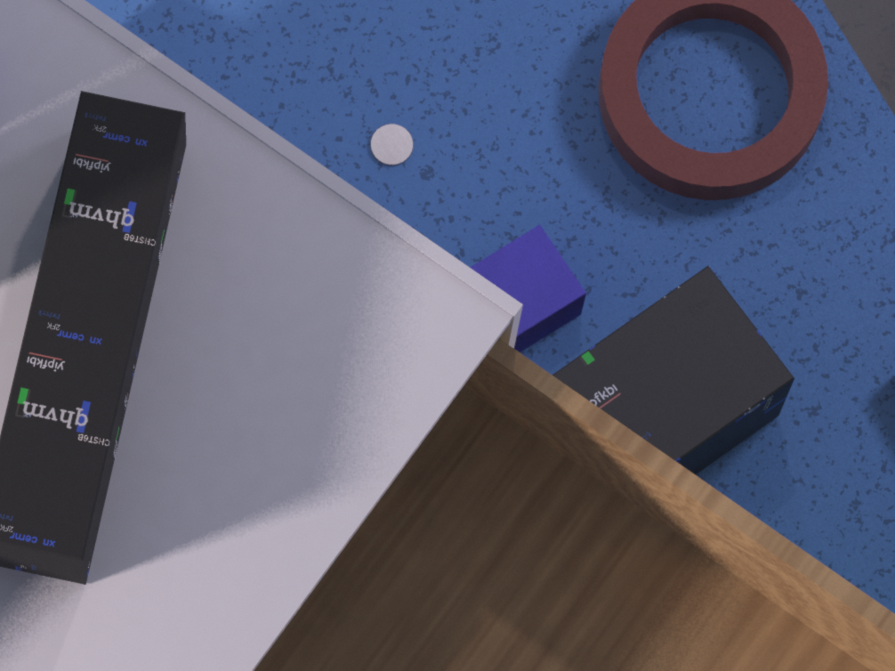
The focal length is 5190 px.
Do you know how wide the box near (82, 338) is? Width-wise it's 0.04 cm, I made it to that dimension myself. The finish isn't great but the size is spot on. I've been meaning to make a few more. It looks closer to 0.04m, so I'd double-check that 0.04 cm.
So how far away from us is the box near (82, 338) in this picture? 1.96m
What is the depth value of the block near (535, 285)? 2.47m
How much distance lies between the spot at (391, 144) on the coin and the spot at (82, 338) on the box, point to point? 0.59m
